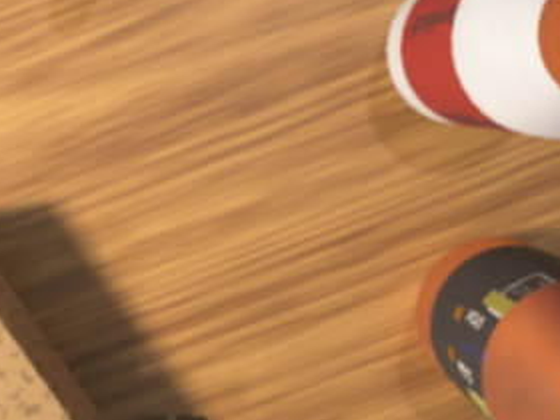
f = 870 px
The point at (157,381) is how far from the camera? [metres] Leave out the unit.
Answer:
0.273
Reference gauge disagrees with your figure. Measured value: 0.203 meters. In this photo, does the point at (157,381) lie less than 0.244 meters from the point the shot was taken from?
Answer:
yep
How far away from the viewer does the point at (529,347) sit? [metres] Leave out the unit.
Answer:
0.155
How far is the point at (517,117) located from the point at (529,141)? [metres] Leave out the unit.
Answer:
0.06
